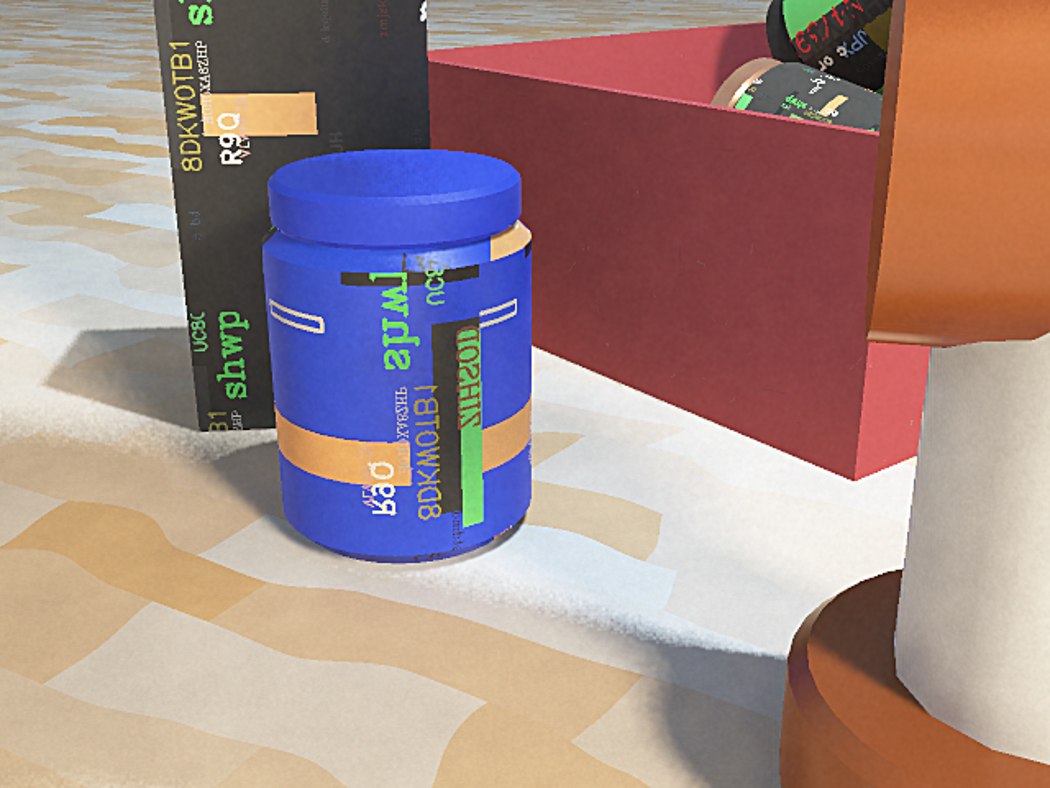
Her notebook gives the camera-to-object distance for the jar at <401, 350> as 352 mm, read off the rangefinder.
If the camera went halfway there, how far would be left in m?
0.176 m

